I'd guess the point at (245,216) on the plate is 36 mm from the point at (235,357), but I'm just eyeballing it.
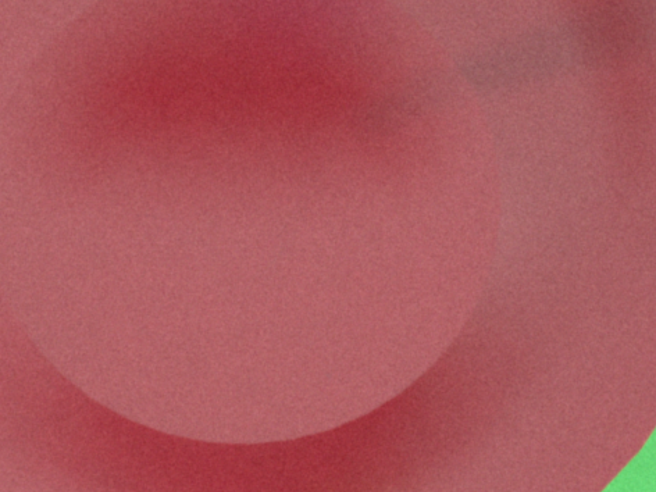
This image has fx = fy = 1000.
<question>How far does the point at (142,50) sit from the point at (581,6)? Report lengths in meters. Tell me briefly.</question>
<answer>roughly 0.081 m</answer>
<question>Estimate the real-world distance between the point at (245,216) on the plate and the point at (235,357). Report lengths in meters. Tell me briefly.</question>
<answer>Just about 0.033 m.</answer>
